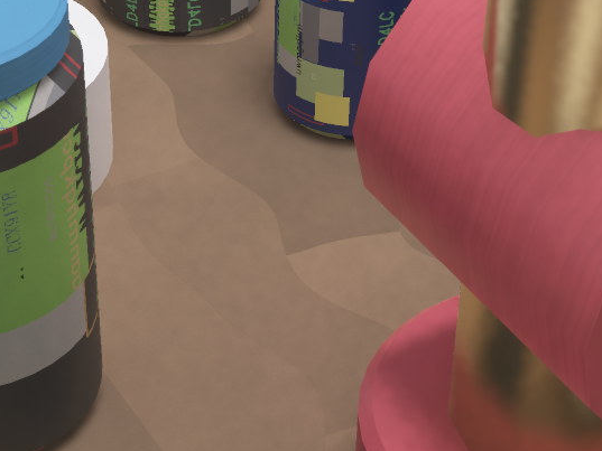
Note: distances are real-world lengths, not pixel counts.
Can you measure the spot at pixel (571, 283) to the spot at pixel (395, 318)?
19.3 cm.

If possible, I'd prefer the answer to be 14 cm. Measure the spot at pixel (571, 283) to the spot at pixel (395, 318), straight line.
19.3 cm.

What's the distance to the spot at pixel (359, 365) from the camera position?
58.5 cm.

